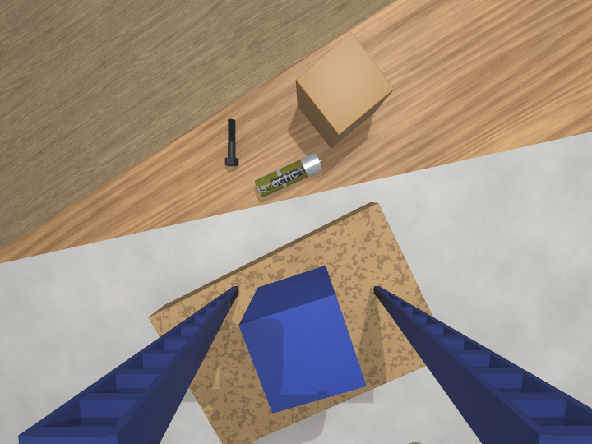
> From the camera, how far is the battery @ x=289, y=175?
6.9 inches
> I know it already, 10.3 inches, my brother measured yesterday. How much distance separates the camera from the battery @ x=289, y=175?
10.3 inches
